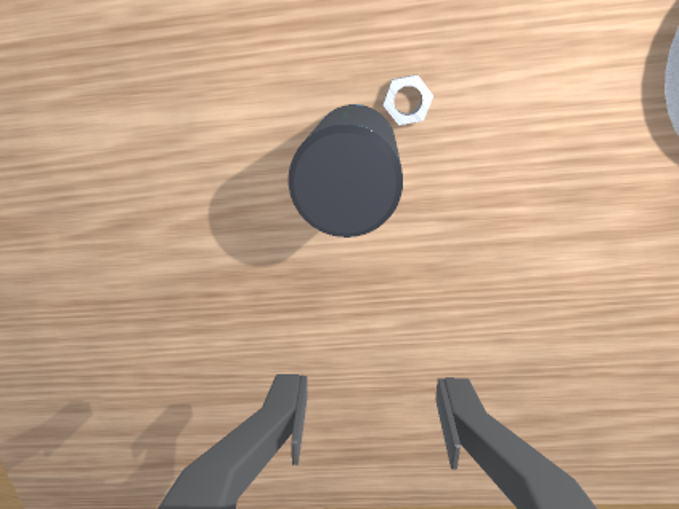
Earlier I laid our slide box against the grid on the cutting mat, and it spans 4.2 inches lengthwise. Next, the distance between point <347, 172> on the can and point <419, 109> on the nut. ~4.6 inches.
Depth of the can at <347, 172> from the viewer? ~10.6 inches.
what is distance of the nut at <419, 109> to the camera ~13.9 inches.
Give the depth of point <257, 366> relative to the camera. ~18.6 inches.
